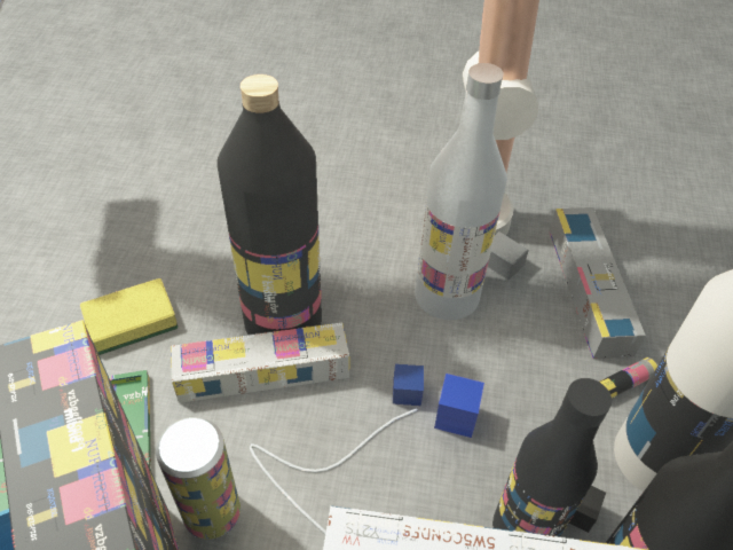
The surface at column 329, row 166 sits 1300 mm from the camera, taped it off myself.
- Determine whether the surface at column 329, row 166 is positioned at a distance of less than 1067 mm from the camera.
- No.
